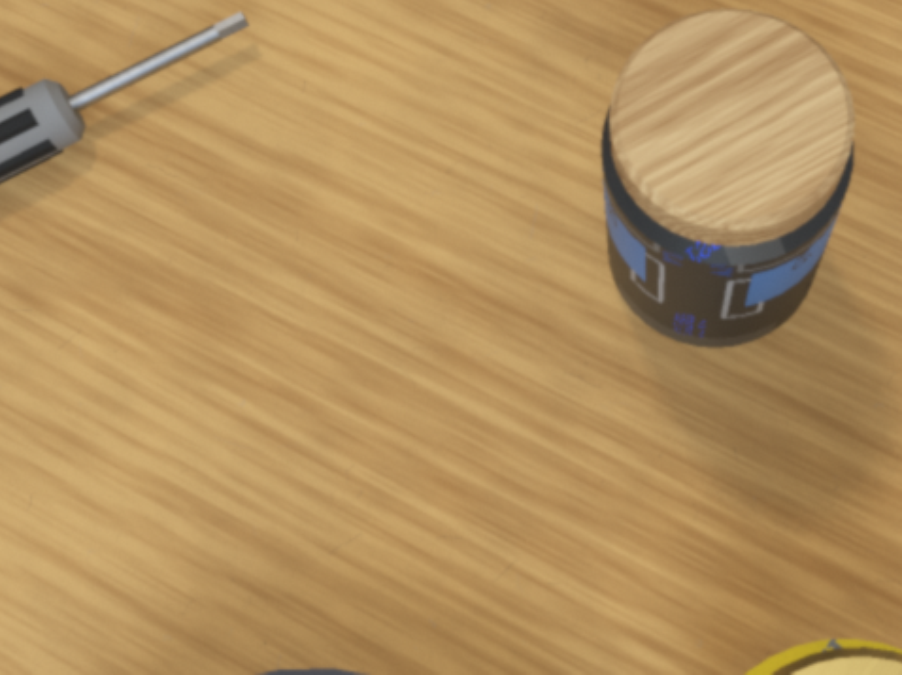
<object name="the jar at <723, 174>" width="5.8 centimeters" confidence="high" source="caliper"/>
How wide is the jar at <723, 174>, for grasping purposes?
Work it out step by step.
Actual size = 5.8 cm (as stated)
Answer: 5.8 cm
